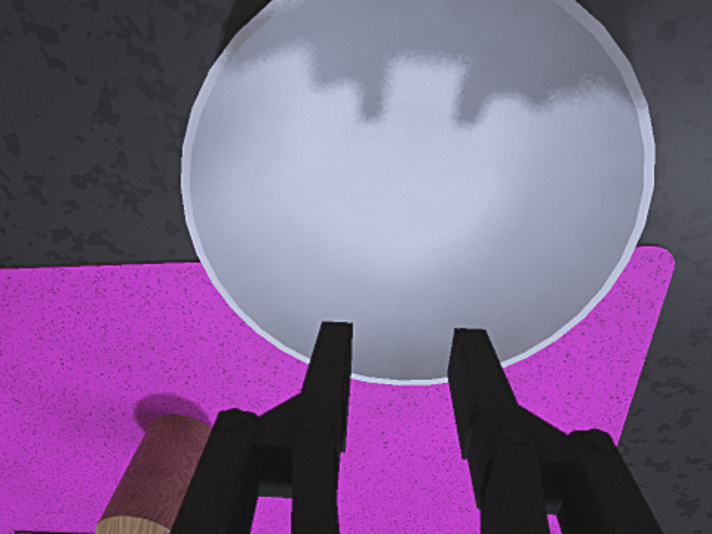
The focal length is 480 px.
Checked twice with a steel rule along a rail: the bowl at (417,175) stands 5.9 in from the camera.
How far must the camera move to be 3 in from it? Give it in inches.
2.9 in

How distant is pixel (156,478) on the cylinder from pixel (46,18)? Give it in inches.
6.7 in

